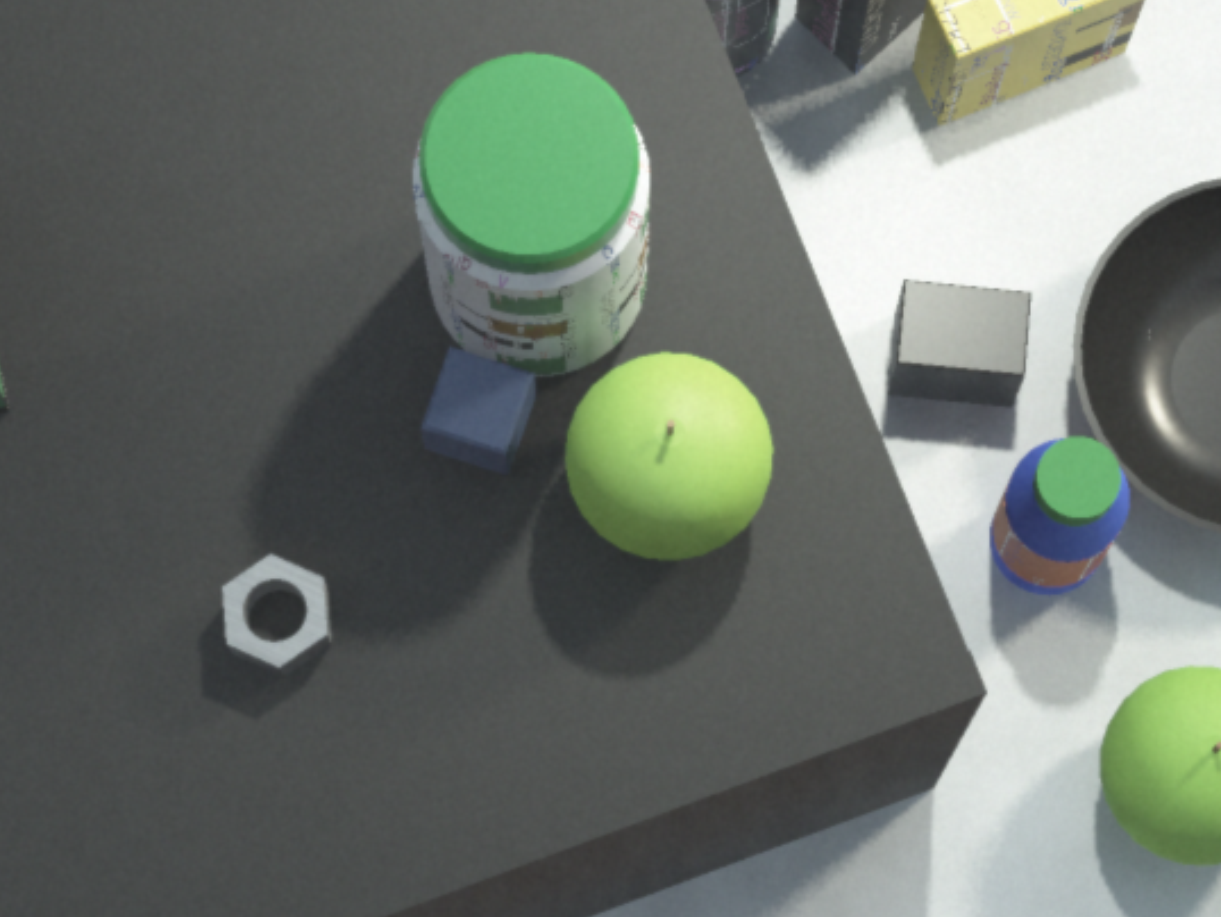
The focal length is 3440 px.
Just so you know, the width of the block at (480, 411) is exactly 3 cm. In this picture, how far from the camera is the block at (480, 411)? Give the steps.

Physical span = 3.0 cm (as stated)
Endpoints: (431, 395), (524, 426)
Span in pixels = √((524 − 431)² + (426 − 395)²) = 98 px
Distance from the camera = focal length × physical span / span in pixels = 3440 × 3.0 / 98 = 105.3 cm
